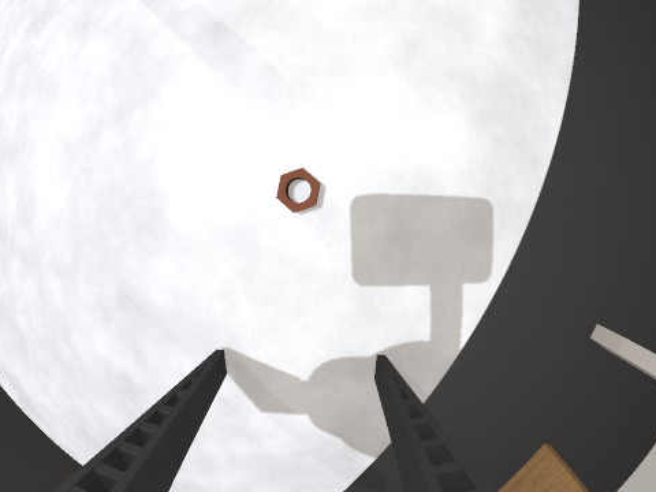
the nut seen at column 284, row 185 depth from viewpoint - 113 mm.
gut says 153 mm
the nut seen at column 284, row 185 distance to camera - 113 mm.
